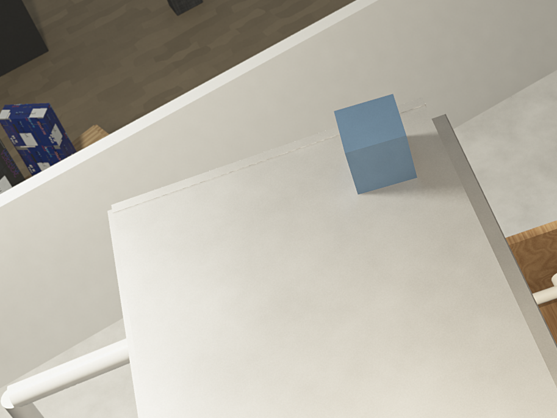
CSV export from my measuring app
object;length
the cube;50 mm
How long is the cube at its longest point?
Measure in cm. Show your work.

Real size = 5.0 cm (as stated)
There's nothing to calculate: the length is 5.0 cm.
